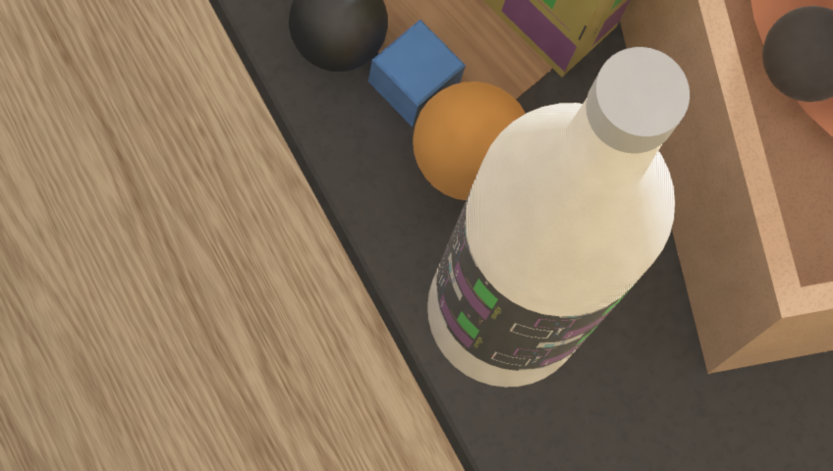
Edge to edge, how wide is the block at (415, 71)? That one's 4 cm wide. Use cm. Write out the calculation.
Real size = 4.0 cm (your figure)
No estimate is needed, so the answer is 4.0 cm.
